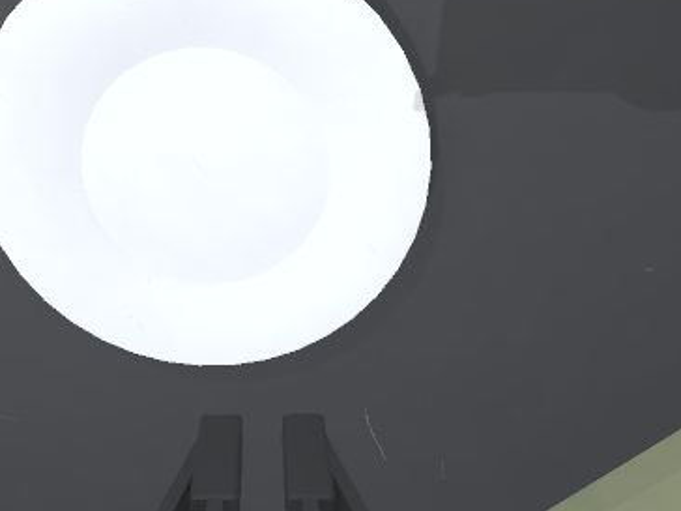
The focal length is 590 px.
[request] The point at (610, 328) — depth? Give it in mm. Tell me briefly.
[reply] Seen from the camera, the point at (610, 328) lies at a depth of 367 millimetres.
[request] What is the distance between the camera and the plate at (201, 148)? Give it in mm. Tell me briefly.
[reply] Along the camera's viewing axis, the plate at (201, 148) is 278 millimetres out.
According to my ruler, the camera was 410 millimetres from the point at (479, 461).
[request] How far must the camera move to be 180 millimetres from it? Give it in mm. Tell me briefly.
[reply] That comes to 230 millimetres.
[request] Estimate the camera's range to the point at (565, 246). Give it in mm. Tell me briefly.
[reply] The distance from the camera to the point at (565, 246) is 334 millimetres.
